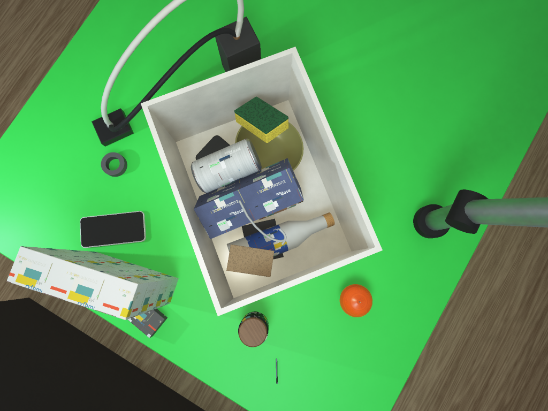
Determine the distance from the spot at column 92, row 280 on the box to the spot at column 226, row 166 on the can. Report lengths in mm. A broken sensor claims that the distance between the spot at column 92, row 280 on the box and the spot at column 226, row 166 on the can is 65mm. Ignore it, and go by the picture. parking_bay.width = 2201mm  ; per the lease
296
